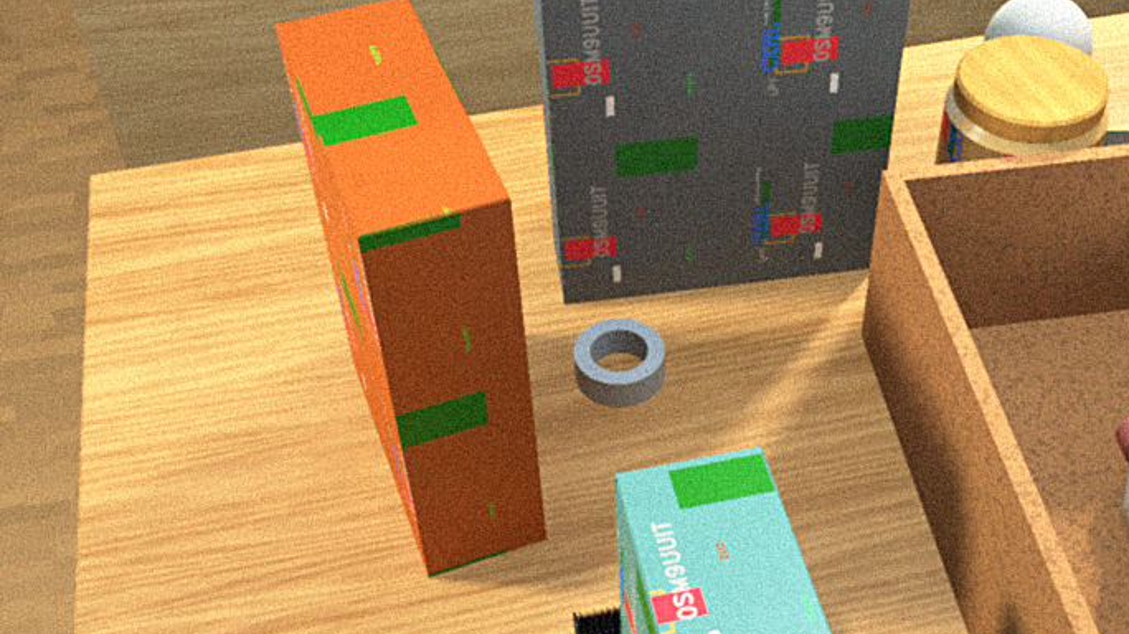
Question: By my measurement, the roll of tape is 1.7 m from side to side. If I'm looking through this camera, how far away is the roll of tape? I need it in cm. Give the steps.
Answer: 1.7 m can't be right, so I'll go by the picture.
Physical span ≈ 4.9 cm
Edges: (575, 363), (664, 363)
Span in pixels = 664 − 575 = 89 px
Focal length ≈ 1460 px
Distance = focal length × physical span ÷ span in pixels = 1460 × 4.9 ÷ 89 = 80.4 cm
